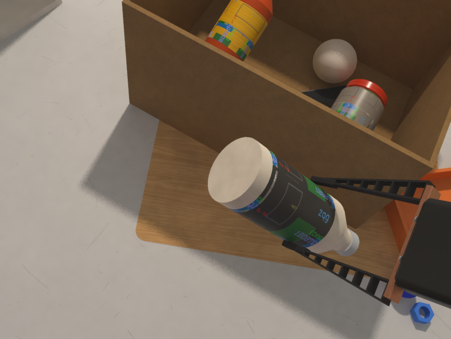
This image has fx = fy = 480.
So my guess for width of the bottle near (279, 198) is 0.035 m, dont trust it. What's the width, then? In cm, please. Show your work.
Distance ≈ 45.7 cm
Edges: (270, 231), (303, 175)
Size in pixels = √((303 − 270)² + (231 − 175)²) = 65 px
Actual size = distance × size in pixels ÷ focal length = 45.7 × 65 ÷ 480 = 6.2 cm
